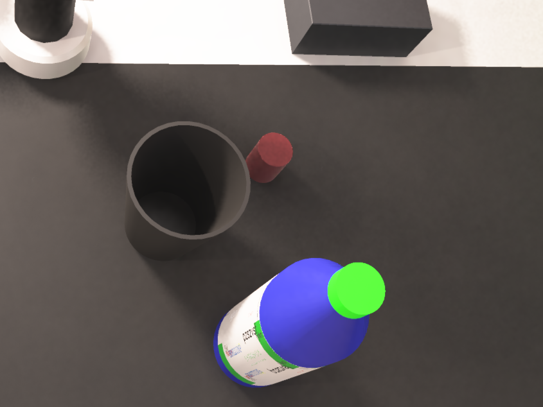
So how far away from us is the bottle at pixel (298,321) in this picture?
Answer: About 48.1 cm.
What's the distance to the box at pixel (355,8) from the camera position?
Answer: About 70.9 cm.
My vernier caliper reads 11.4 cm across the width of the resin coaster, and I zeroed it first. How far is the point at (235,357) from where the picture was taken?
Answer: About 58.4 cm.
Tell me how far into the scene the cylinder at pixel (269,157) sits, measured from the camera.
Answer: About 65.4 cm.
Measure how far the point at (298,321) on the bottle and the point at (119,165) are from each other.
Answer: About 24.7 cm.
